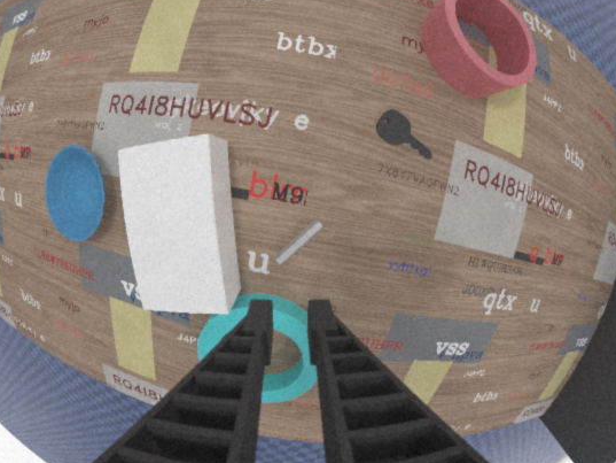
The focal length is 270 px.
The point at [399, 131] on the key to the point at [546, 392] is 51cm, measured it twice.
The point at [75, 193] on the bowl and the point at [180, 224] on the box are 15cm apart.
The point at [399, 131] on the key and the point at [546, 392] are 51cm apart.
